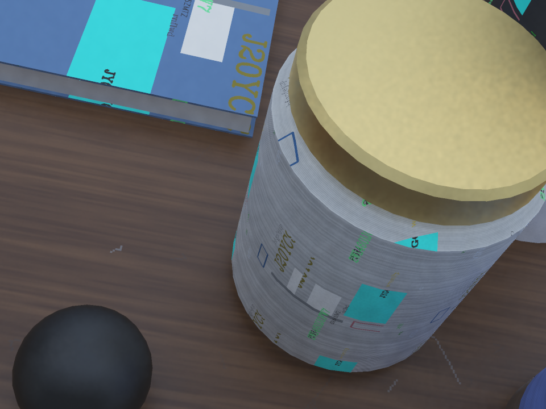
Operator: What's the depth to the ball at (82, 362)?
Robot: 8.1 inches
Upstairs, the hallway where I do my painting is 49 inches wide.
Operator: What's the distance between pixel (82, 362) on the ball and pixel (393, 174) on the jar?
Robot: 4 inches
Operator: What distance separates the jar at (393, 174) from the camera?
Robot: 6.7 inches
